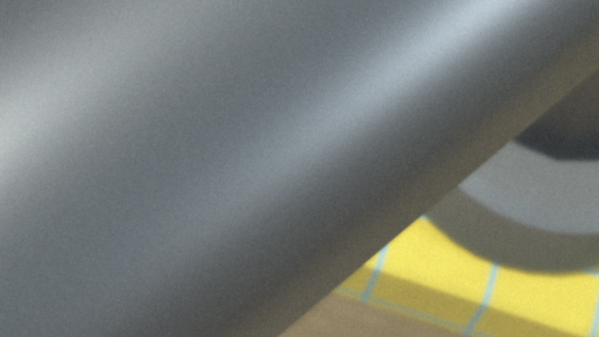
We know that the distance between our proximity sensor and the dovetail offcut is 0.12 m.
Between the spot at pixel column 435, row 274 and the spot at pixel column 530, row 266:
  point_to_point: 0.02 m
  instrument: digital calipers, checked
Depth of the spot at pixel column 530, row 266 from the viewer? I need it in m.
0.298 m from the camera.

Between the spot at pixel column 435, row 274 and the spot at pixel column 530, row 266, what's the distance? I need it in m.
0.02 m, going by the figure you gave.

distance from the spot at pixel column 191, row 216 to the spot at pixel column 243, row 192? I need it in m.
It comes to 0.004 m.

